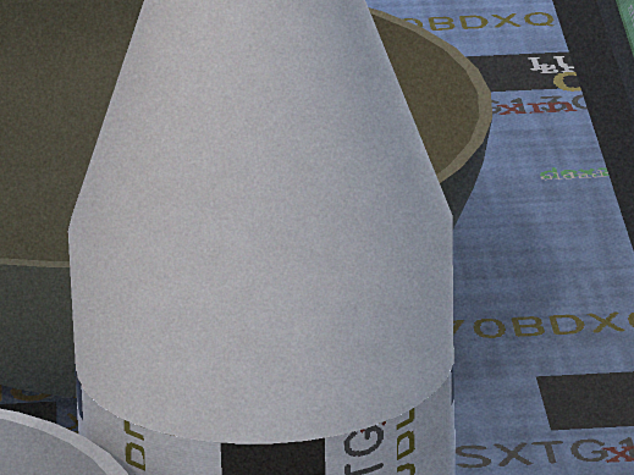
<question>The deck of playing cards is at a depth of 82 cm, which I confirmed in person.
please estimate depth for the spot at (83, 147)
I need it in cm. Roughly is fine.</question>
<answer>Its depth is about 90 cm.</answer>
